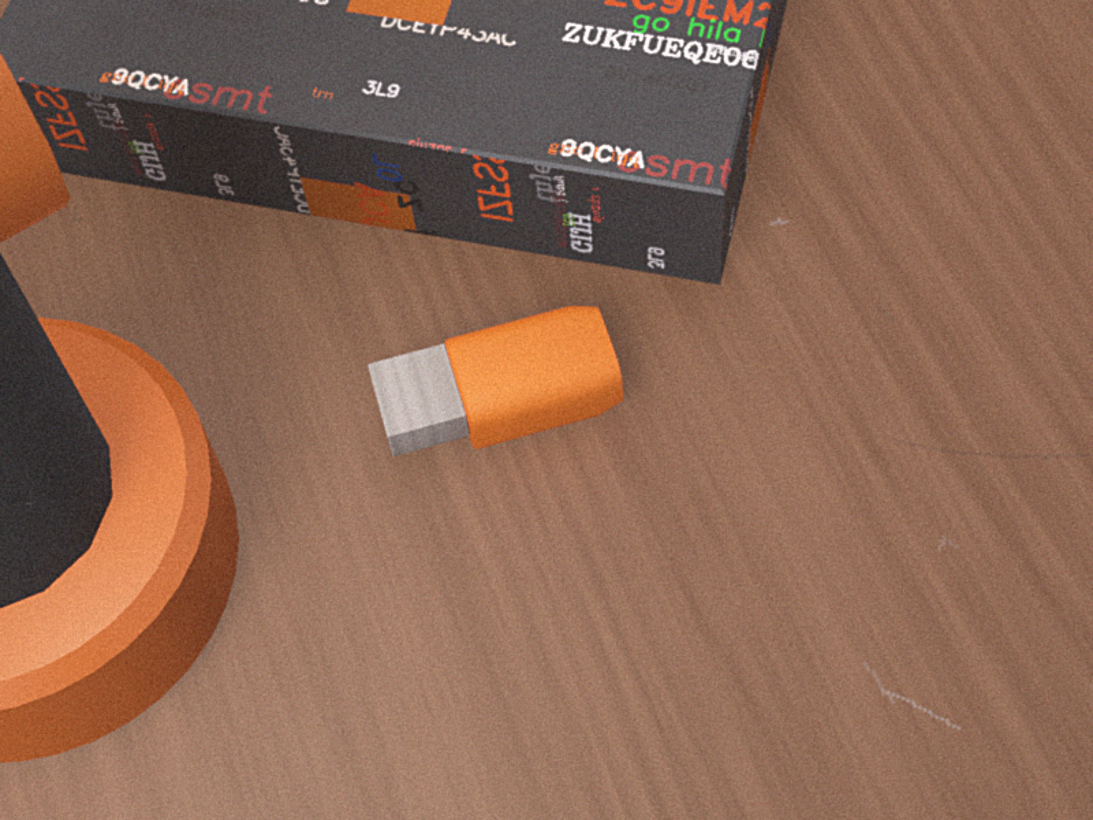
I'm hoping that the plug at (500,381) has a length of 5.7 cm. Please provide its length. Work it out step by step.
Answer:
Depth: about 37.9 cm
Edge pixels: (381, 416), (613, 352)
Span in pixels = sqrt((613 - 381)^2 + (416 - 352)^2) = 241 px
Focal length: about 1760 px
Real span = depth * span in pixels / focal length = 37.9 * 241 / 1760 = 5.2 cm
